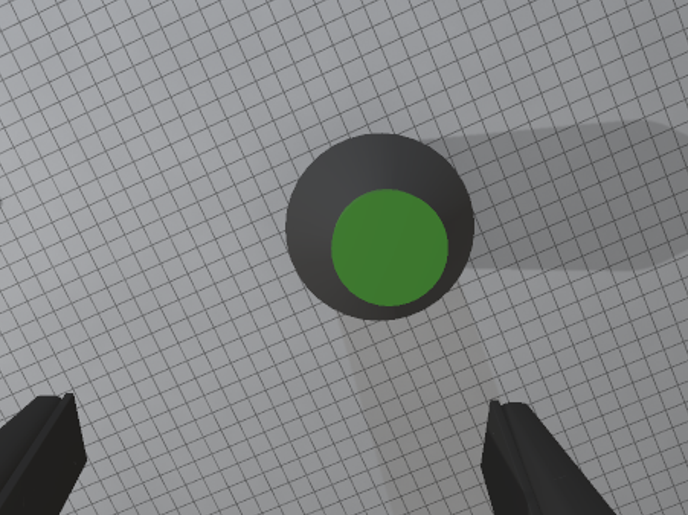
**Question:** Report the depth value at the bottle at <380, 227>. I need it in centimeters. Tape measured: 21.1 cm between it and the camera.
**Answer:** 21.1 cm.

